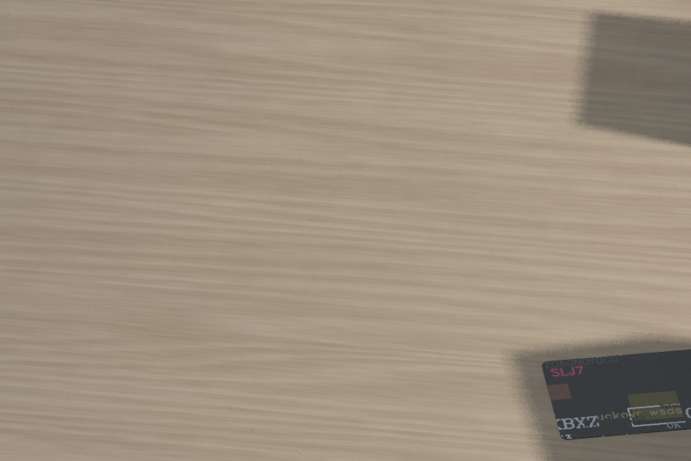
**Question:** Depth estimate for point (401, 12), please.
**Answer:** 1.45 meters

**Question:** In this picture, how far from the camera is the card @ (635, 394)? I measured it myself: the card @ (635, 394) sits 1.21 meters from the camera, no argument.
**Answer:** 1.21 meters

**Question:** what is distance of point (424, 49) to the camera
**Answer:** 1.42 meters

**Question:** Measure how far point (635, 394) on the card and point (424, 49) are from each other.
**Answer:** 0.3 meters

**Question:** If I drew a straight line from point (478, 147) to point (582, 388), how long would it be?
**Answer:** 0.19 meters

